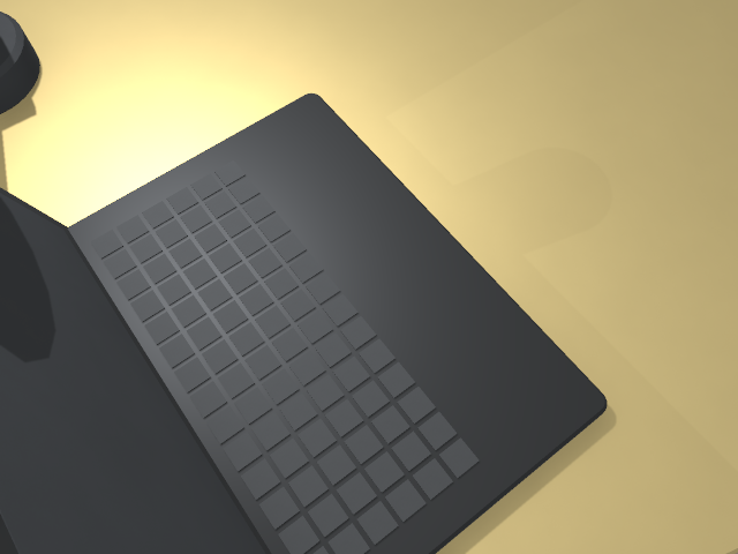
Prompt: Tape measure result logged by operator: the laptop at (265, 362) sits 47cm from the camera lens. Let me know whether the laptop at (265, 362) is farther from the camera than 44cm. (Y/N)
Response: Y

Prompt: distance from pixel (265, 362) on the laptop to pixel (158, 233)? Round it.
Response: approx. 14cm

